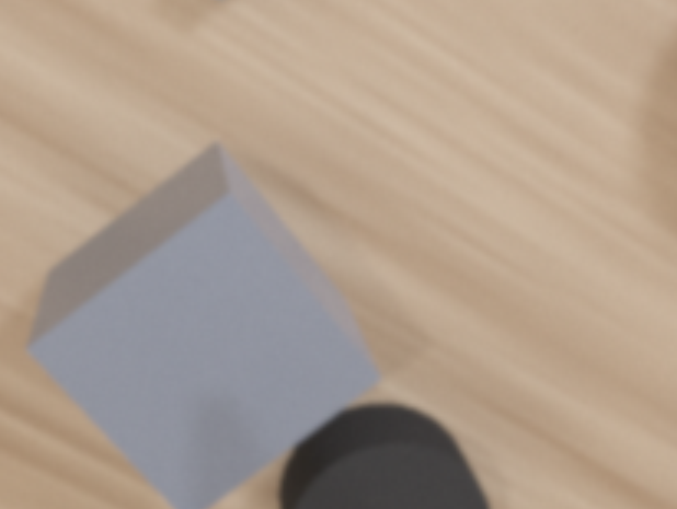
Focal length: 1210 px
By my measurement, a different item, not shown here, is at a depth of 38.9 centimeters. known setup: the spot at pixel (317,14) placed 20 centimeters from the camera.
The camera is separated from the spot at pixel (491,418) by 22.6 centimeters.
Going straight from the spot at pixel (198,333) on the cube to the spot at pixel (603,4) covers 9 centimeters.
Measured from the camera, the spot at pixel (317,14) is 20 centimeters away.
